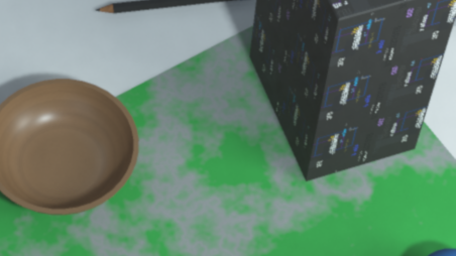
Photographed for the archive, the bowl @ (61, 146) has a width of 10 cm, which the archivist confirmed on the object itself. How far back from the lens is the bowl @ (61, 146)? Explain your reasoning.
Physical size = 10.0 cm (from the question)
Edge pixels: (9, 197), (111, 95)
Size in the image = √((111 − 9)² + (197 − 95)²) = 144 px
Focal length ≈ 1580 px
Depth = focal length × physical size / size in the image = 1580 × 10.0 / 144 = 109.7 cm
